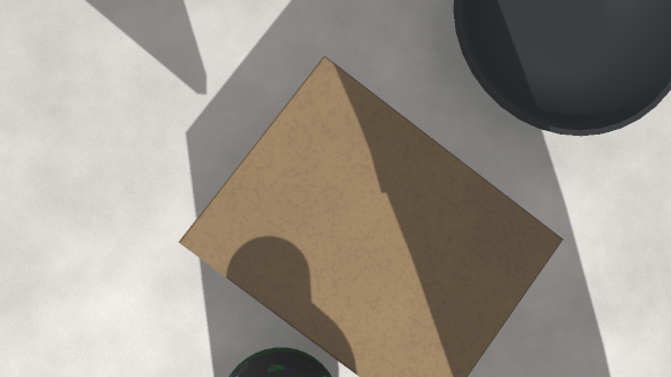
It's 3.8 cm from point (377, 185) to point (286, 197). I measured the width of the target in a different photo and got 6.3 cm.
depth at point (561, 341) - 37.1 cm
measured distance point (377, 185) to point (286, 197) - 3.8 cm
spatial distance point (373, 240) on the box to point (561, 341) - 15 cm
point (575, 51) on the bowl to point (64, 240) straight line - 28.8 cm
